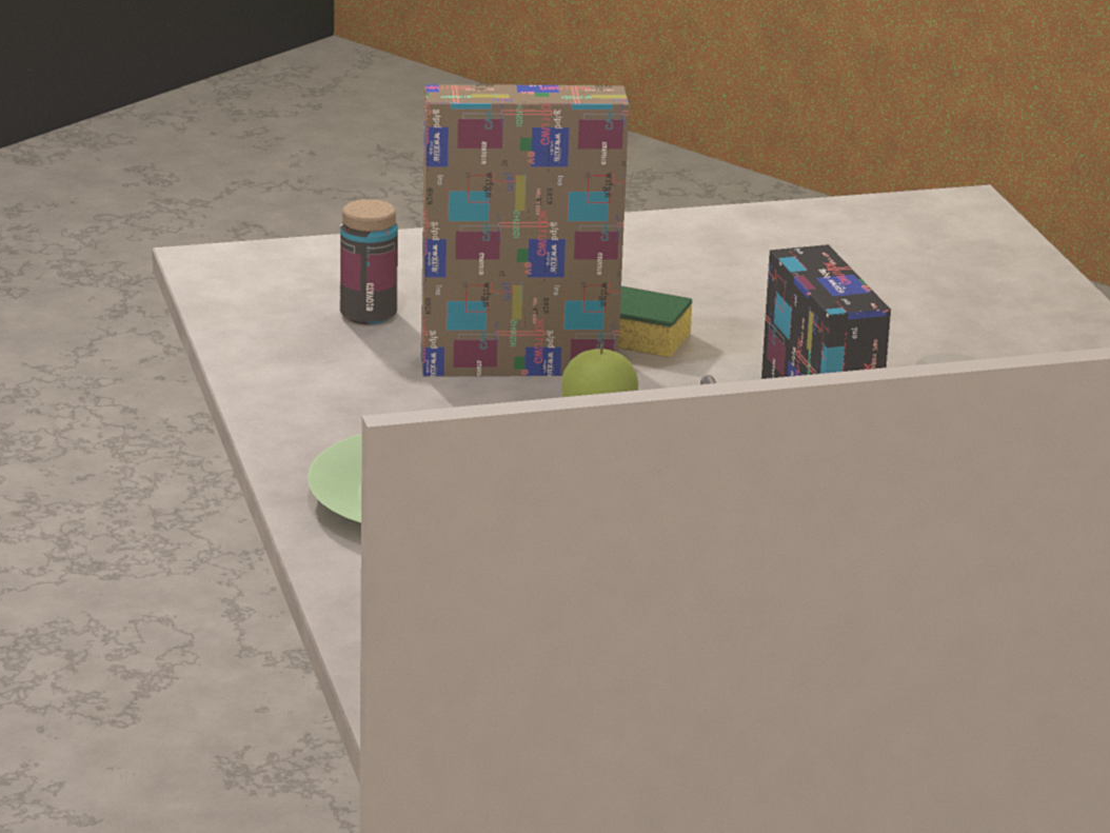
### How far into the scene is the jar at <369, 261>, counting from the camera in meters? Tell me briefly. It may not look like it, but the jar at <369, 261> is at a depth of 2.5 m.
Using the given value, 2.5 m.

